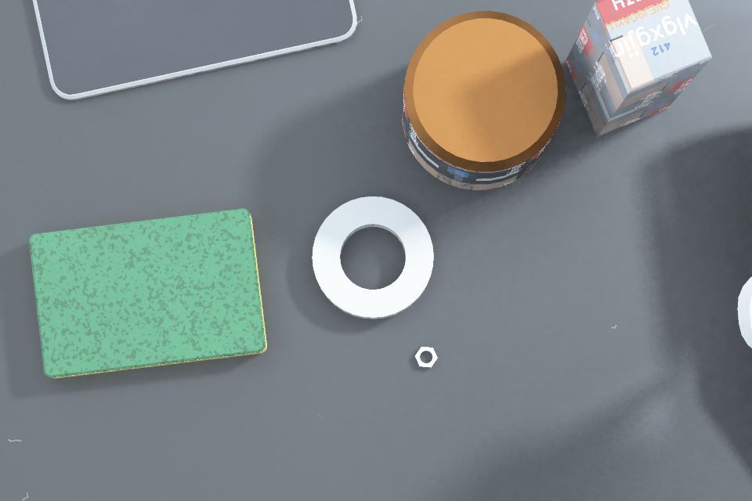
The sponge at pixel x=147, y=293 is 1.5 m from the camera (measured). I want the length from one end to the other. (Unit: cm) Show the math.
Depth ~ 150.0 cm (your figure)
Endpoints: (36, 307), (258, 280)
Span in pixels = sqrt((258 - 36)**2 + (307 - 280)**2) = 224 px
Focal length ~ 2950 px
True span = depth * span in pixels / focal length = 150.0 * 224 / 2950 = 11.4 cm
